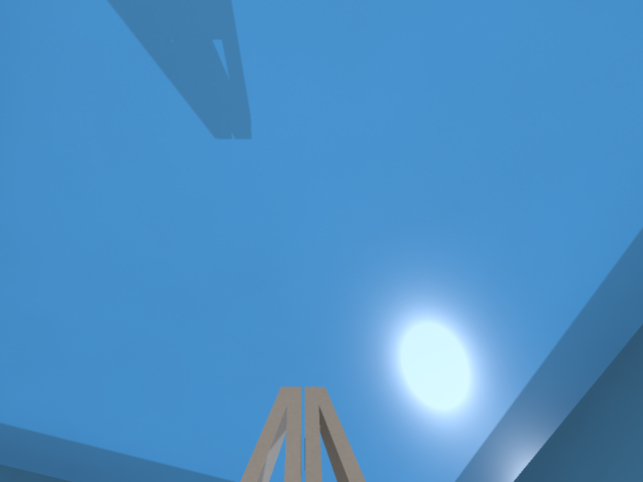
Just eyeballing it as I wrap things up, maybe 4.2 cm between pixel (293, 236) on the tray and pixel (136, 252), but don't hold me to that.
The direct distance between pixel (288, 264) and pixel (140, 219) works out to 4.7 cm.
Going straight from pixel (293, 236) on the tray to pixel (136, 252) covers 4.9 cm.
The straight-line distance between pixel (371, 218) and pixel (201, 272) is 5.5 cm.
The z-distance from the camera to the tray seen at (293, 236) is 14.7 cm.
